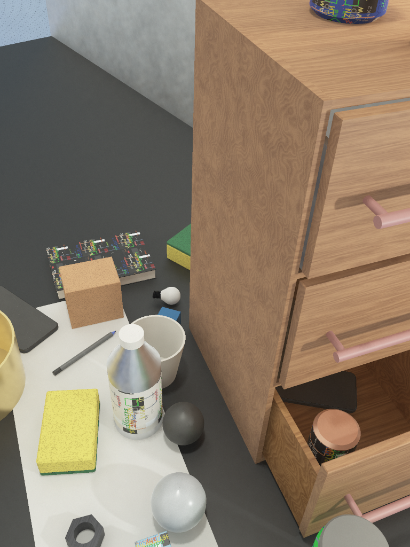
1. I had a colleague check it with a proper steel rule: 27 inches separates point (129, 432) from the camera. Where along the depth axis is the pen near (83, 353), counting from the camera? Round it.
Approx. 31 inches.
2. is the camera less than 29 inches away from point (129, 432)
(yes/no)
Yes.
